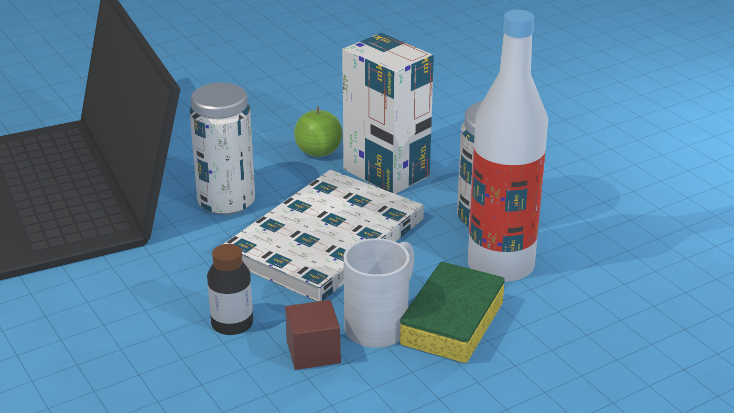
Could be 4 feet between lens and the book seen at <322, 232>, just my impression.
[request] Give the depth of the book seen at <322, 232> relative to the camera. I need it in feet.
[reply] approximately 4.6 feet
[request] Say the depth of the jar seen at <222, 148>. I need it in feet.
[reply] approximately 4.6 feet
